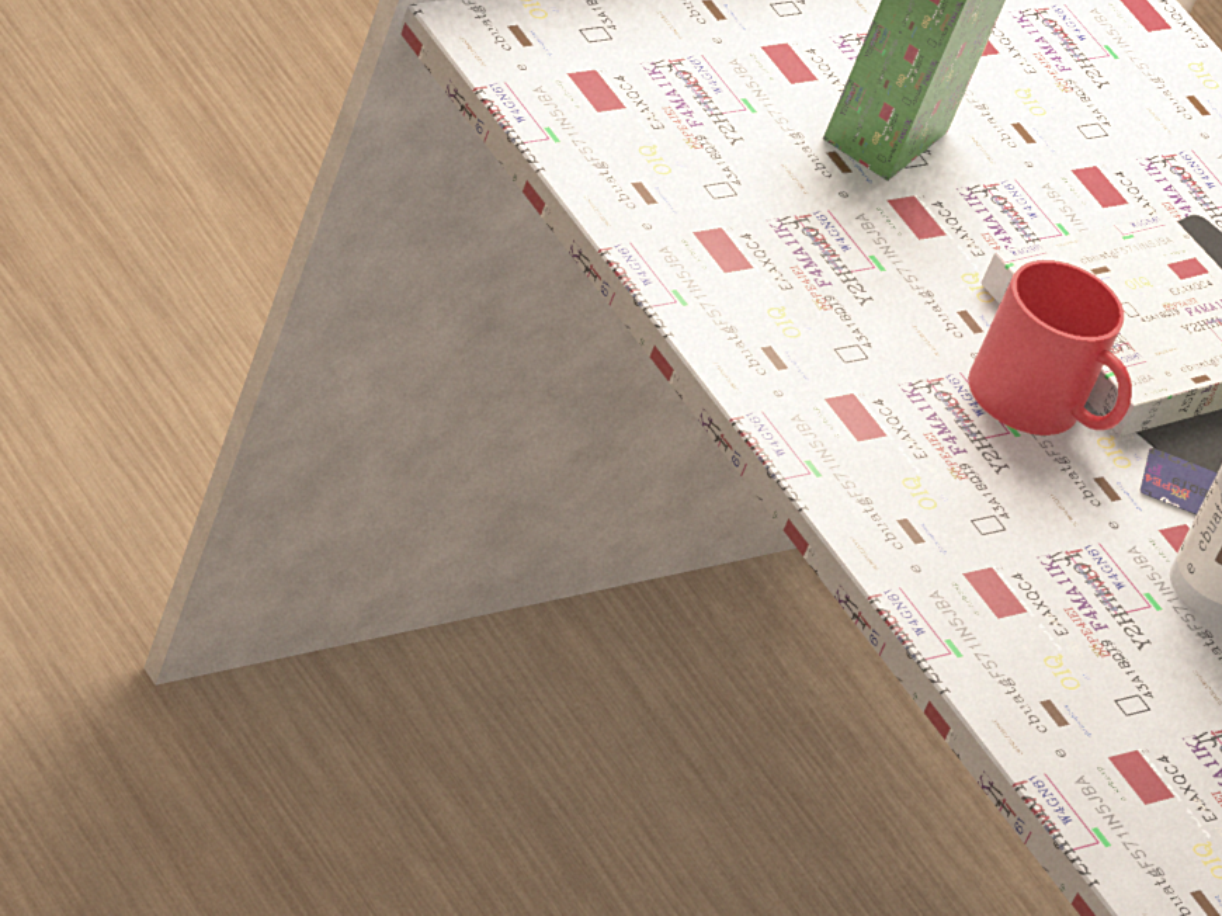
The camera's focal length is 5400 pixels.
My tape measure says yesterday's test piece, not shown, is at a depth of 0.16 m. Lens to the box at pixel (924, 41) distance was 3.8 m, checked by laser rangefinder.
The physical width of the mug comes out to 0.11 m.
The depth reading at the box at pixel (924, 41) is 3.8 m.
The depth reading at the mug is 3.66 m.
